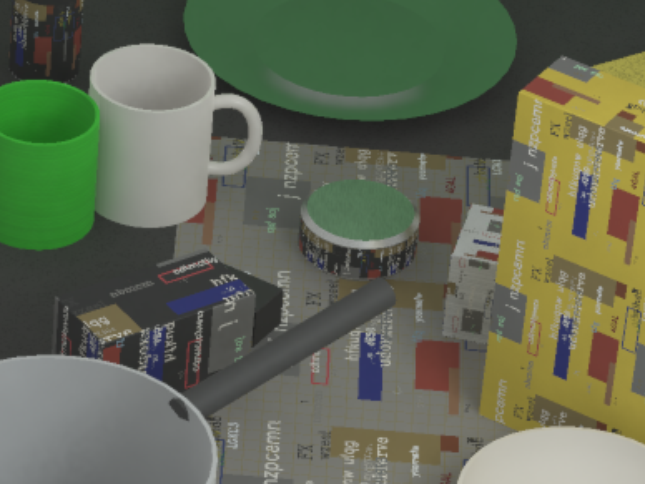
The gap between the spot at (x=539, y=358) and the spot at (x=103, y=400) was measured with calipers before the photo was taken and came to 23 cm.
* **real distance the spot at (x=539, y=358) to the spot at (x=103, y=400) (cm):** 23
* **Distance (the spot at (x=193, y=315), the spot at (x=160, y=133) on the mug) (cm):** 16
